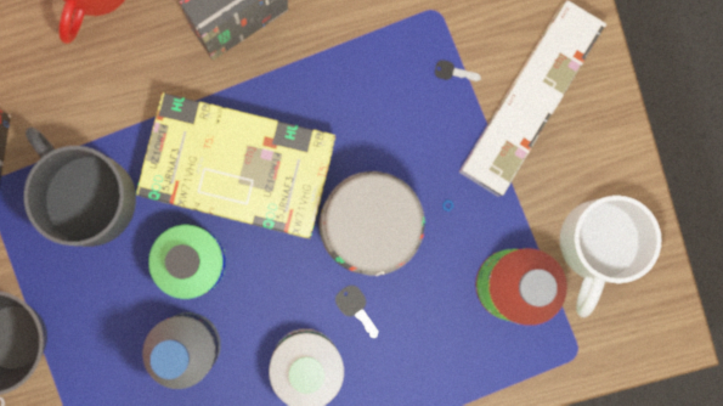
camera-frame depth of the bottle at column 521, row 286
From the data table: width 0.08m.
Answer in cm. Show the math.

Real size ≈ 8.0 cm (given)
Edges: (521, 249), (521, 323)
Size in pixels = 323 - 249 = 74 px
Focal length ≈ 1590 px
Depth = focal length · real size / size in pixels = 1590 · 8.0 / 74 = 171.9 cm
